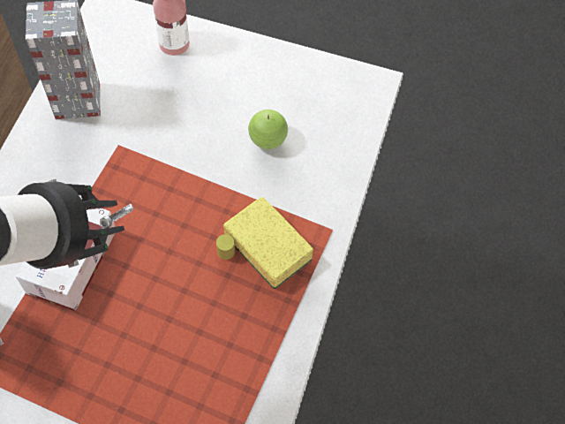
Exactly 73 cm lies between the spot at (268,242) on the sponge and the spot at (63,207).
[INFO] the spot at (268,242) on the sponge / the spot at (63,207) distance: 73 cm.
